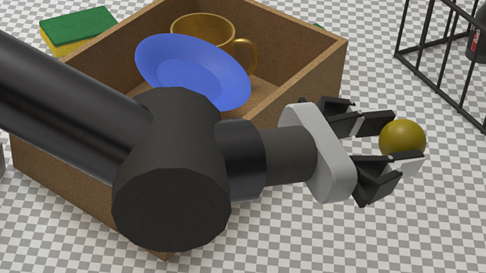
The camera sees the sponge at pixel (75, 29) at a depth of 1371 mm.
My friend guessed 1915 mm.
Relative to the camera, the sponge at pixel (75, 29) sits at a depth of 1371 mm.
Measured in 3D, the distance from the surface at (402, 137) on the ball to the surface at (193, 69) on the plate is 429 mm.
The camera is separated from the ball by 799 mm.
